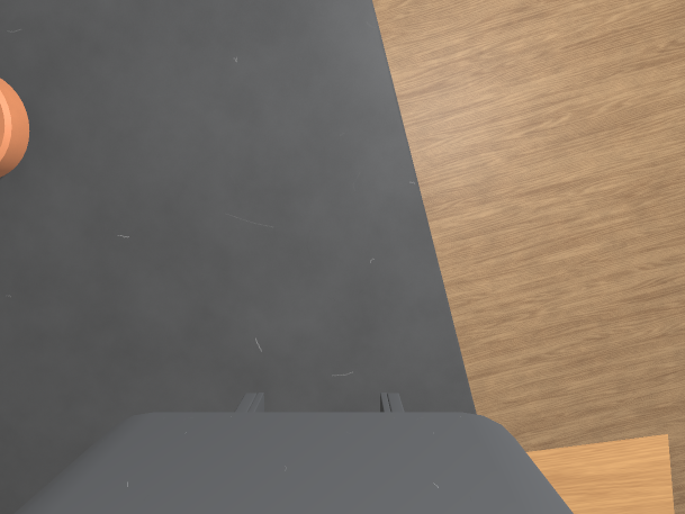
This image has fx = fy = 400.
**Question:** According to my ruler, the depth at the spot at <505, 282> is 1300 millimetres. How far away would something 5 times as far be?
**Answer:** That would be 6500 millimetres.

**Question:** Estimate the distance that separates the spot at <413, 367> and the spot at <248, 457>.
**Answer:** I get 289 millimetres.

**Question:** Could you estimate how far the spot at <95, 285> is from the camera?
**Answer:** 356 millimetres.

